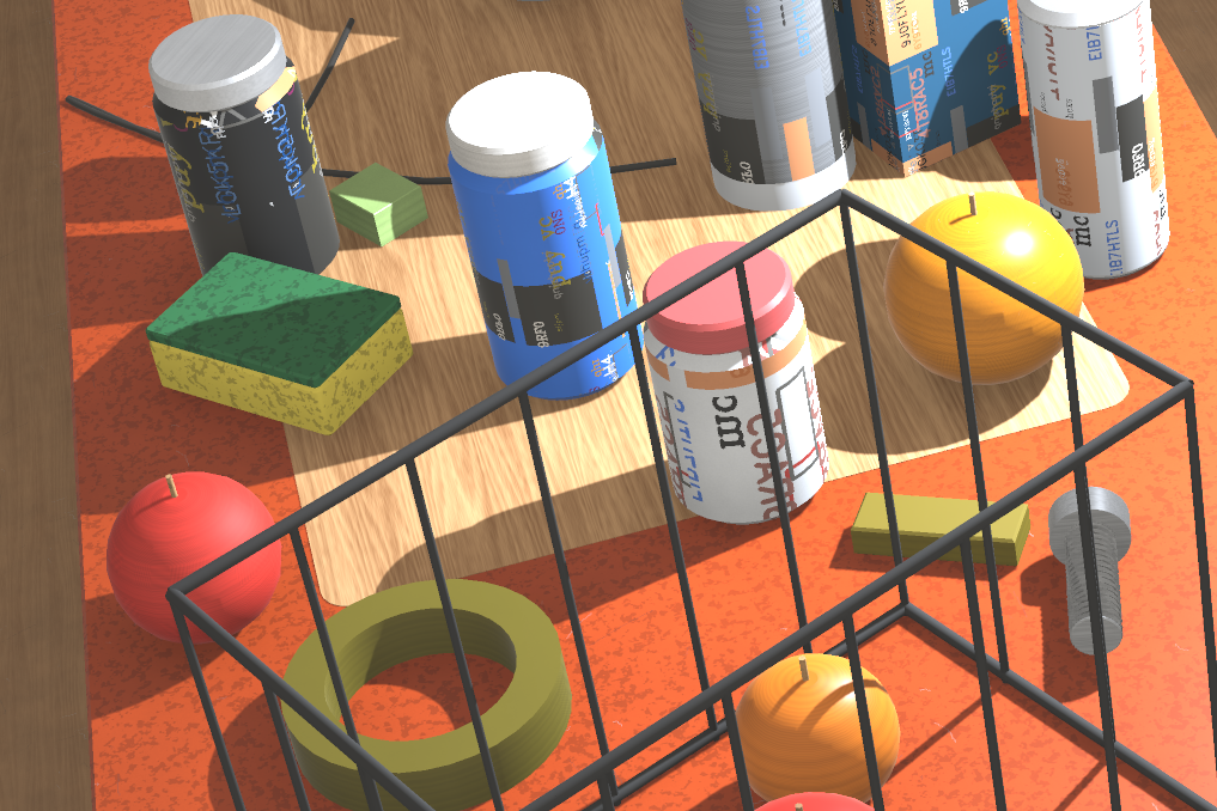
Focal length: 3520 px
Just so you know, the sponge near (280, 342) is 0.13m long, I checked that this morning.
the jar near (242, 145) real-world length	0.14m
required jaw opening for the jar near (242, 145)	0.08m
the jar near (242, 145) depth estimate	1.9m
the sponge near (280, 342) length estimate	0.13m
